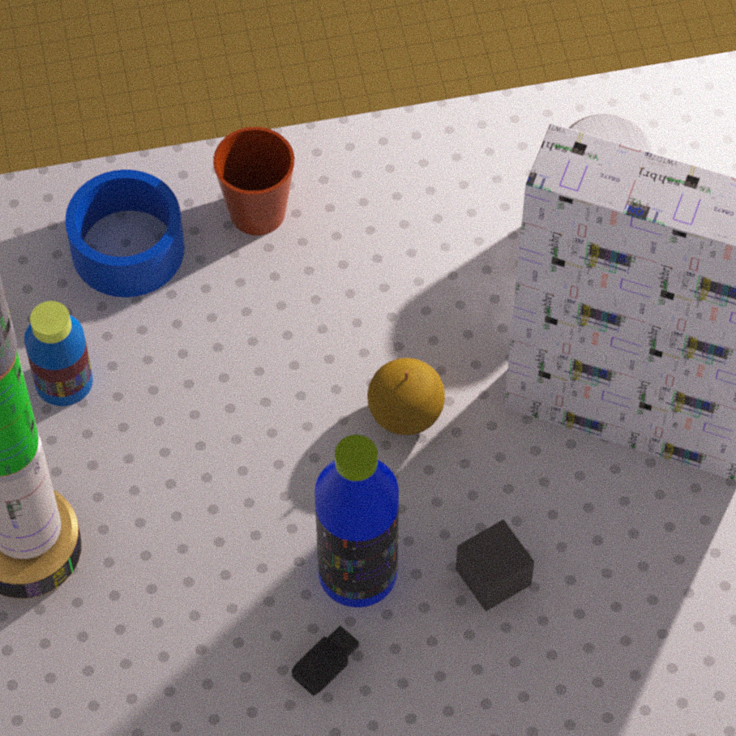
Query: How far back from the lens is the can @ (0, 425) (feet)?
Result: 5.4
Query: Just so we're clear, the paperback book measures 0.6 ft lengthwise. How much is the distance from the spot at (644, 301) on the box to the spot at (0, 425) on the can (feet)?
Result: 1.5
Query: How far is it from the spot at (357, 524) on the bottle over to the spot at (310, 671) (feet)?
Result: 0.5
